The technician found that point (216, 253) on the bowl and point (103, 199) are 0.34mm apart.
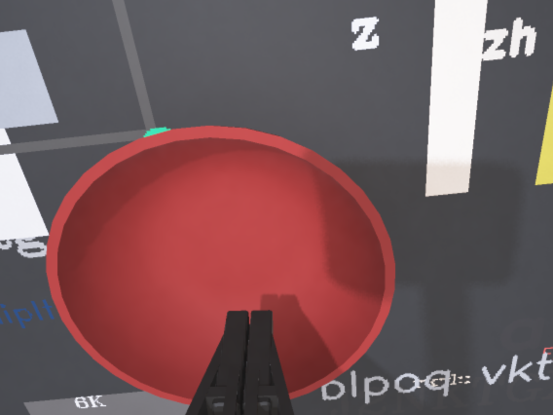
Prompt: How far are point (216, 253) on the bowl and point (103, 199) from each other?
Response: That 0.34mm doesn't fit this picture. I'd estimate 44mm.

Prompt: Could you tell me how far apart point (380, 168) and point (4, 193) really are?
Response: It comes to 129mm.

